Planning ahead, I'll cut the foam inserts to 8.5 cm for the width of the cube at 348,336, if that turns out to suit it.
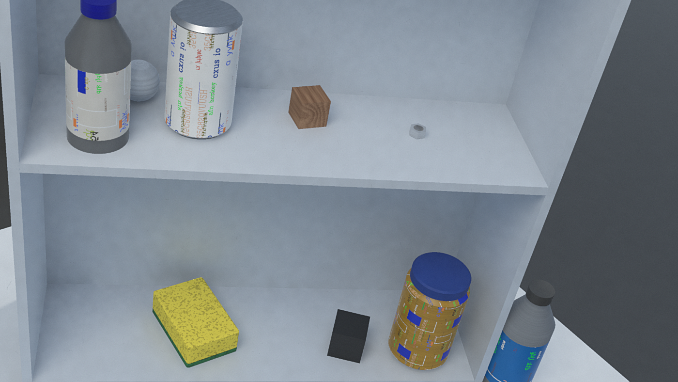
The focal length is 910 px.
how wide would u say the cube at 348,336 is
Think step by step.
Depth ≈ 106.4 cm
Opposite edges: (332, 332), (365, 340)
Size in pixels = sqrt((365 - 332)^2 + (340 - 332)^2) = 34 px
Physical size = depth * size in pixels / focal length = 106.4 * 34 / 910 = 4.0 cm
